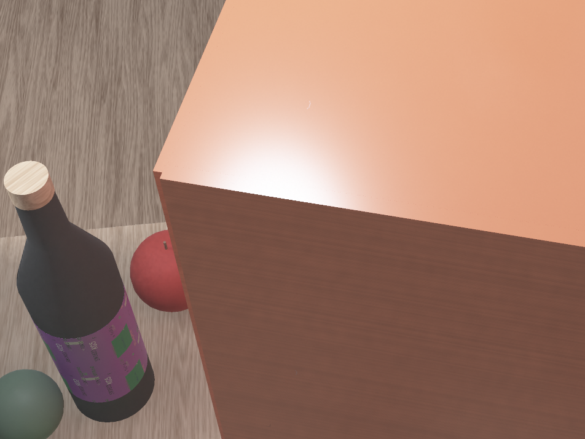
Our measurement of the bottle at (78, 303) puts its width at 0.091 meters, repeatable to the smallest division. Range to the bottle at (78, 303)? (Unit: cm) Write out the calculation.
Actual size = 9.1 cm (from the question)
Edge pixels: (28, 312), (117, 268)
Apparent size = √((117 − 28)² + (312 − 268)²) = 99 px
Focal length ≈ 960 px
Distance = focal length × actual size ÷ apparent size = 960 × 9.1 ÷ 99 = 88.2 cm
